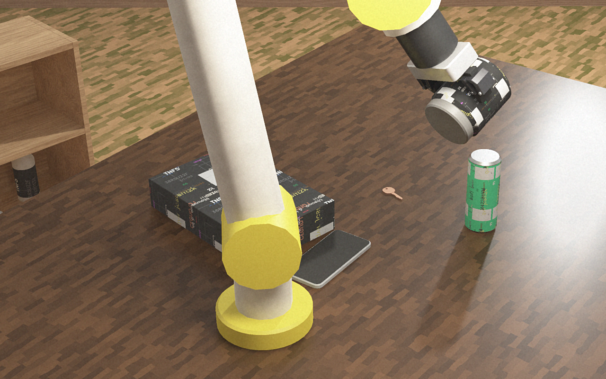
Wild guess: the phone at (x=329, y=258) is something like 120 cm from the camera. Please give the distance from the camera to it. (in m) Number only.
1.73

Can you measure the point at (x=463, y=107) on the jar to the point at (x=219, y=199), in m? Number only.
0.55

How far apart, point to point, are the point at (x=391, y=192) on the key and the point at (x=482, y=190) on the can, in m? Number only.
0.21

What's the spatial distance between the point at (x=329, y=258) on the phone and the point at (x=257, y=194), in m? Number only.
0.32

